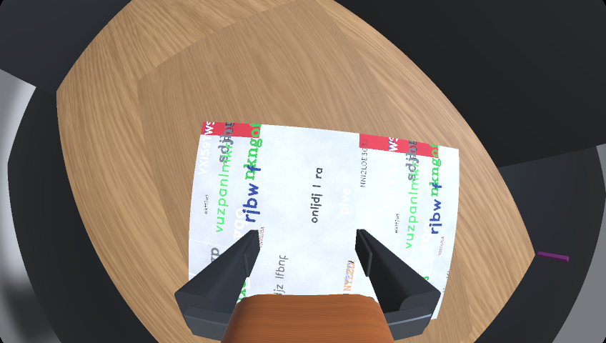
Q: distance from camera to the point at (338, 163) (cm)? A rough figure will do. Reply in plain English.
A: The camera is separated from the point at (338, 163) by 21 cm.
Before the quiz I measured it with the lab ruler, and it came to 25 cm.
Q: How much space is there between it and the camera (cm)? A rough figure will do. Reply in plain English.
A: The range from the camera to the point at (338, 163) is 25 cm.
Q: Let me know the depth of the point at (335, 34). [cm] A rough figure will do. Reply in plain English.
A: The z-distance from the camera to the point at (335, 34) is 27 cm.
